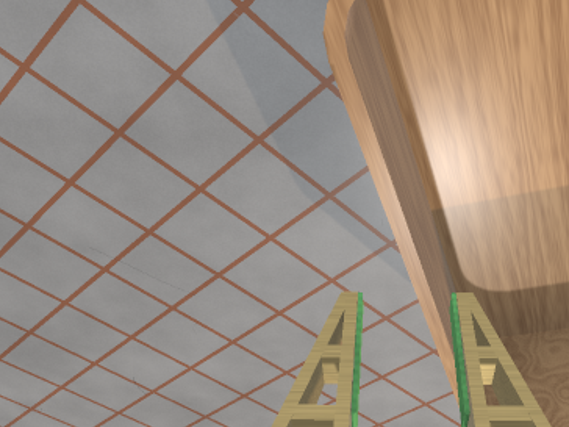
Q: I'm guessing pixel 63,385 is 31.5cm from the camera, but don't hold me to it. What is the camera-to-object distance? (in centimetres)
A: about 35.1cm
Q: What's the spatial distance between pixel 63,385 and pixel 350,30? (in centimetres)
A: about 29.6cm
